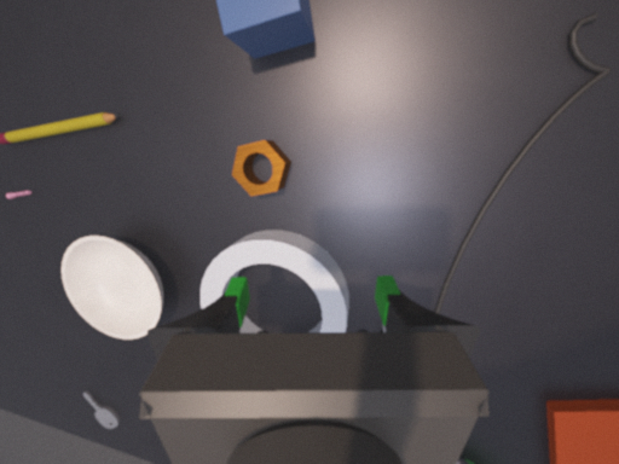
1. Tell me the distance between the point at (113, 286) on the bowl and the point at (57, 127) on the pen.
about 134mm
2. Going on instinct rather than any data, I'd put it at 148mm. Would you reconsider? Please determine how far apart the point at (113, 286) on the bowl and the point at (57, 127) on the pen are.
about 134mm
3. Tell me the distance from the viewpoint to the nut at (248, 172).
about 187mm
